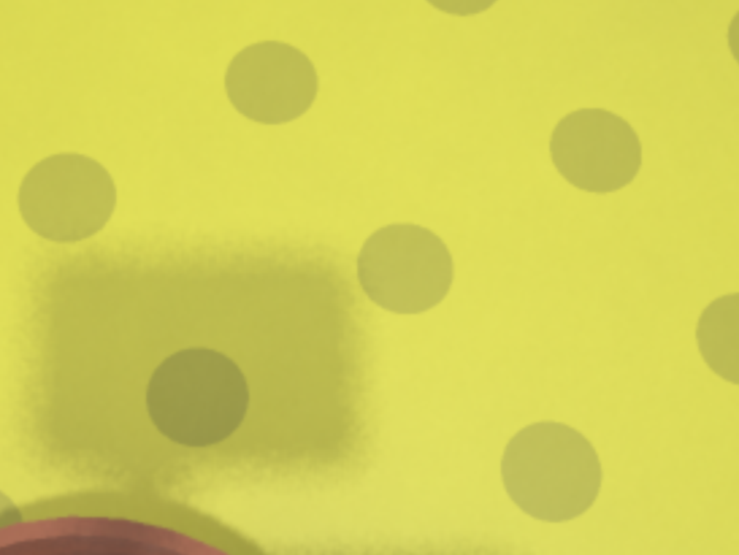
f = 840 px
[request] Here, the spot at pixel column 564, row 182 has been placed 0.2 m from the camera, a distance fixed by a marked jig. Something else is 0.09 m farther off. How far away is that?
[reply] 0.29 m
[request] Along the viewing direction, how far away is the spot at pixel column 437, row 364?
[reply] 0.18 m
